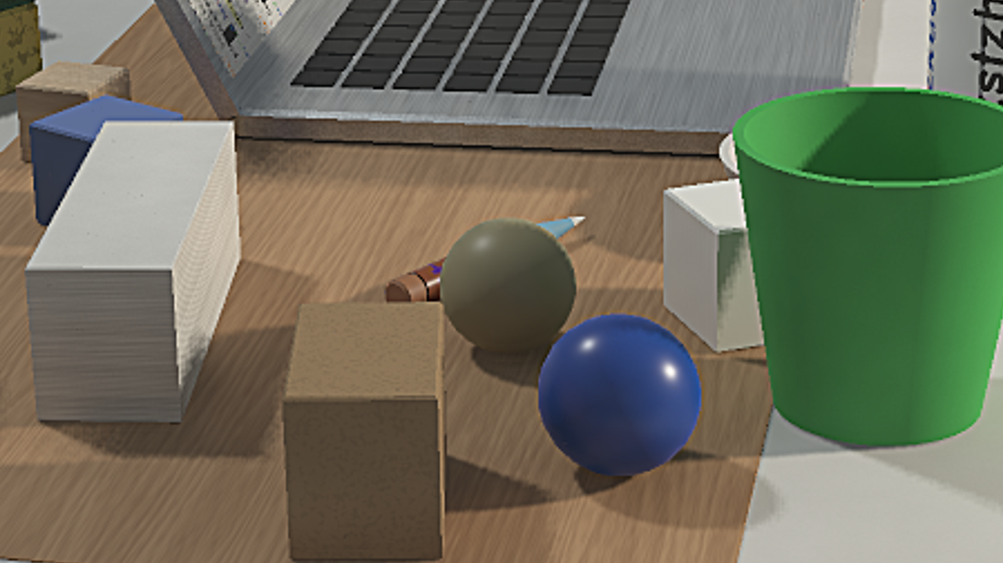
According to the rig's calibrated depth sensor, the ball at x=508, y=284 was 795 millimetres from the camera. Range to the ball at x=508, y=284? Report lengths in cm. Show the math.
Depth = 79.5 cm (from the question)
So the depth is 79.5 cm.
